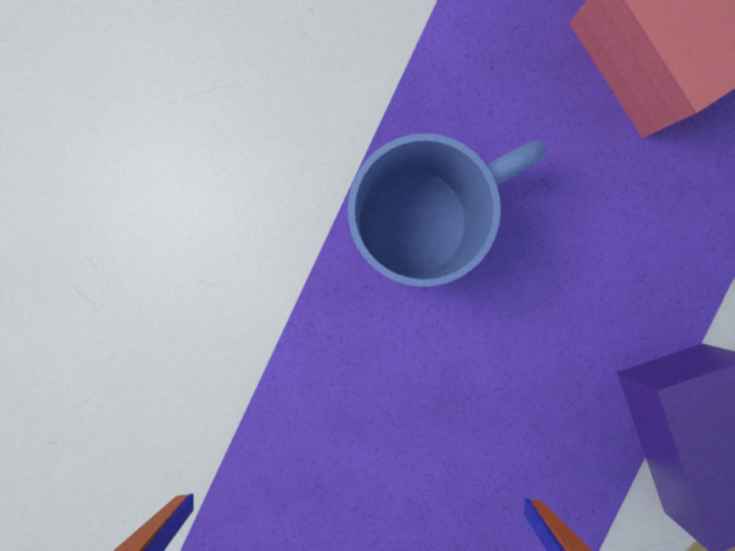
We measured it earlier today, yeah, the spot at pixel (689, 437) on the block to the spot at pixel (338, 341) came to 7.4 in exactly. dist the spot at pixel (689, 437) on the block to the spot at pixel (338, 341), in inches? 7.4 in
